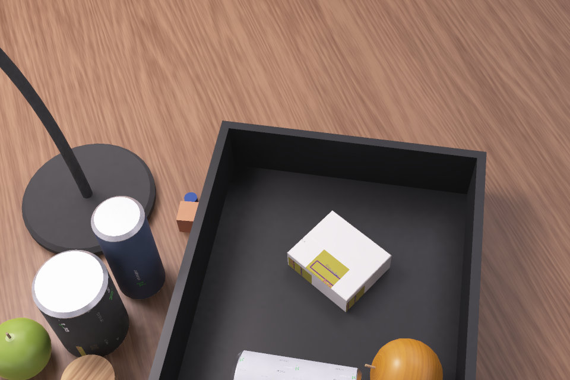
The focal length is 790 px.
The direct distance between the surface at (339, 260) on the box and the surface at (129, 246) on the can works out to 22.6 cm.
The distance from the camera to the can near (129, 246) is 77.3 cm.
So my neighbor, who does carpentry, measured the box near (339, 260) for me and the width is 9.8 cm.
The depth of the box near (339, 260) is 93.2 cm.
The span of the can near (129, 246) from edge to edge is 5.7 cm.
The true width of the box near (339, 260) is 9.8 cm.
